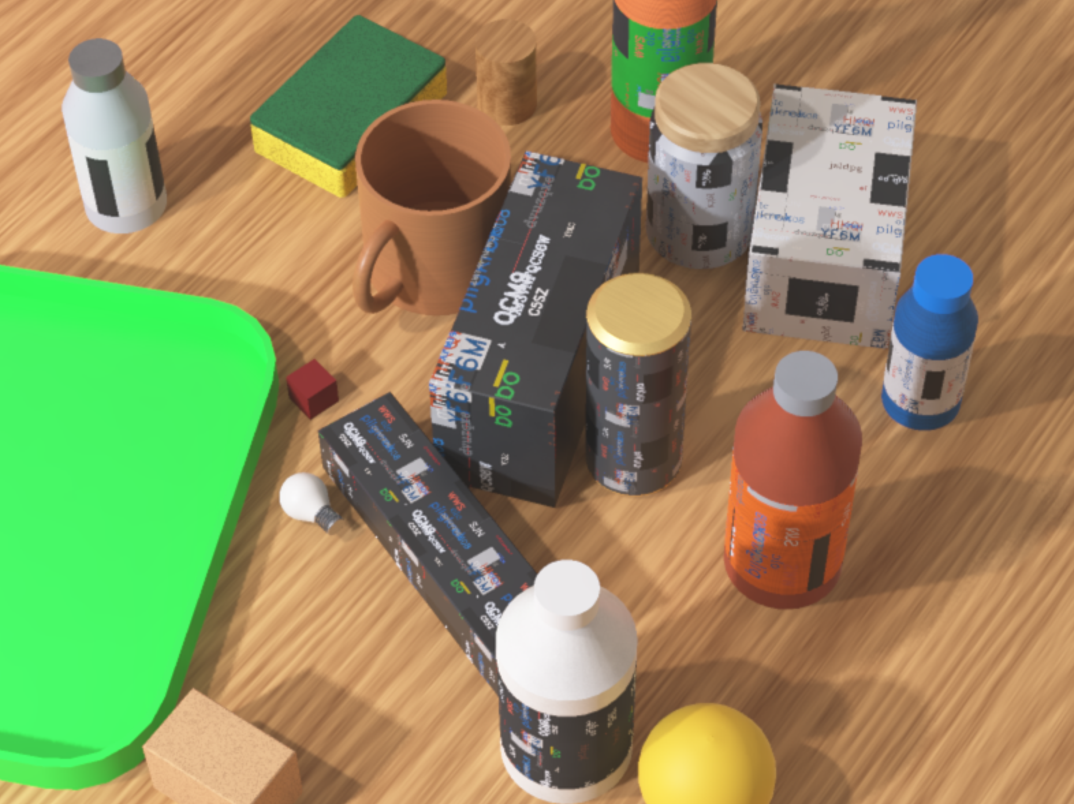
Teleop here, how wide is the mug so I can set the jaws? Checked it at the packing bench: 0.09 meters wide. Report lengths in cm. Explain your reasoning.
Real size = 9.0 cm (from the question)
There's nothing to calculate: the width is 9.0 cm.
